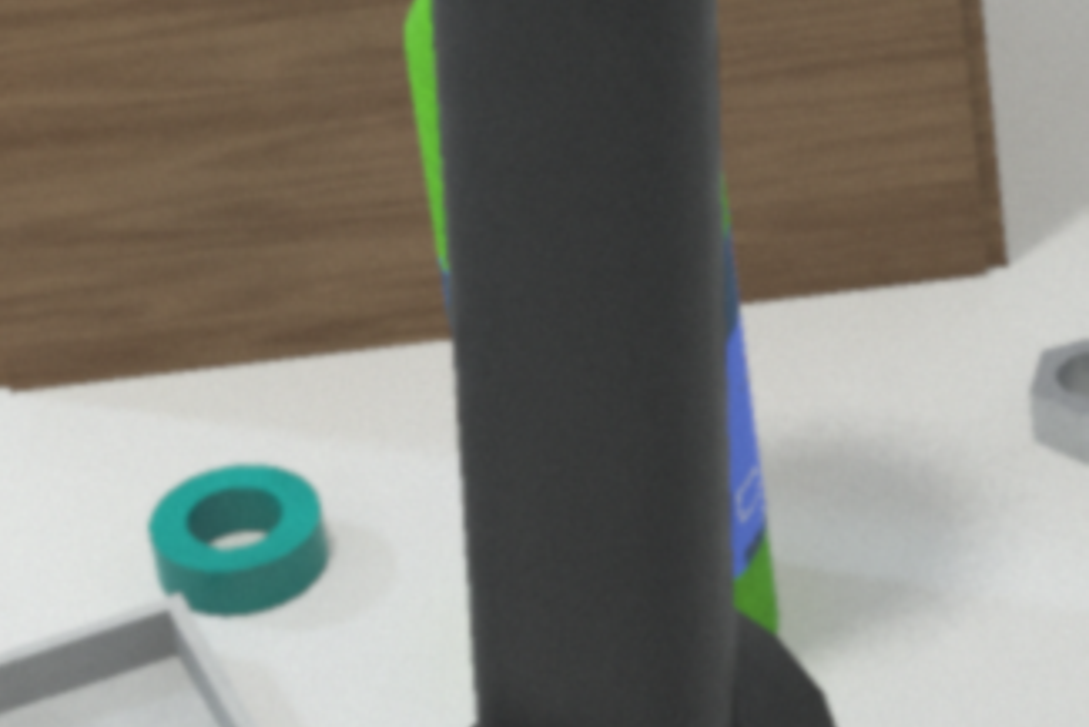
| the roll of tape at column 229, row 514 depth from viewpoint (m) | 2.13 |
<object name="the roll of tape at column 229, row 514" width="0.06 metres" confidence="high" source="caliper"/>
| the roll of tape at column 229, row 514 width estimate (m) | 0.06 |
